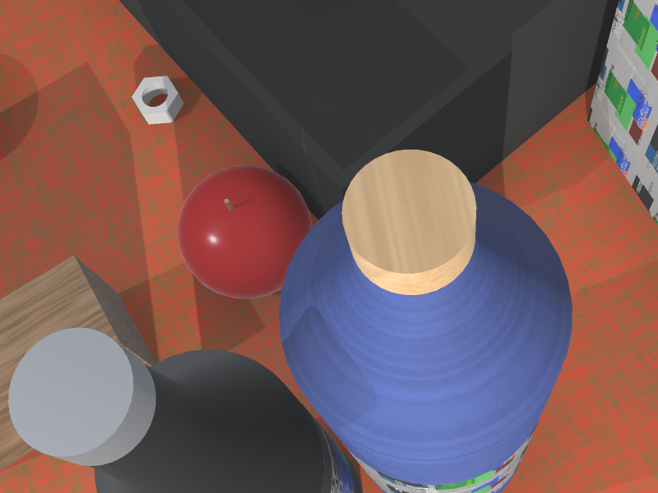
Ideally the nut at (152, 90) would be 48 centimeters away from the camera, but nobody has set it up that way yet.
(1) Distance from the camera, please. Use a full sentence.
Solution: The camera is separated from the nut at (152, 90) by 58.8 centimeters.
